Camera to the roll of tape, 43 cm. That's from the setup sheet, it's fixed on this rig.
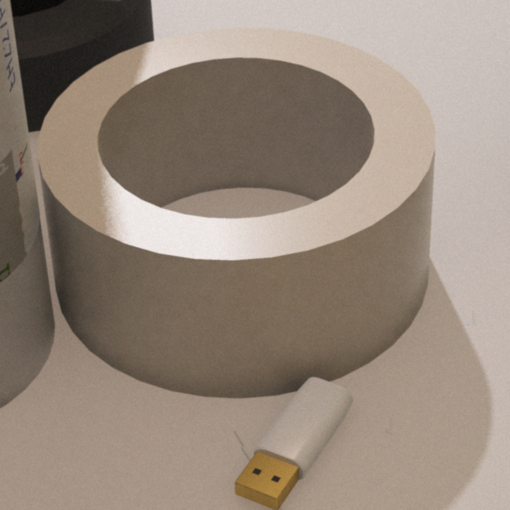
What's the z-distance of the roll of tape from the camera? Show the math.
Distance from the camera = 43.0 cm (as stated)
No estimate is needed, so the answer is 43.0 cm.
